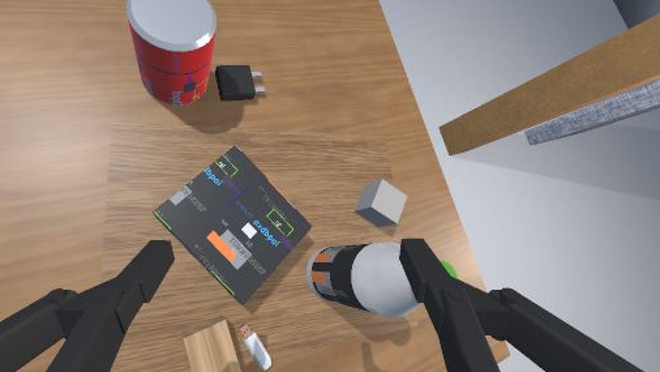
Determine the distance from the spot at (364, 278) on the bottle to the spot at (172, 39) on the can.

Estimated: 10 inches.

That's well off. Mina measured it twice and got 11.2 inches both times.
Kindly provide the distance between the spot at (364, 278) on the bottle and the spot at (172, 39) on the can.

It comes to 11.2 inches.

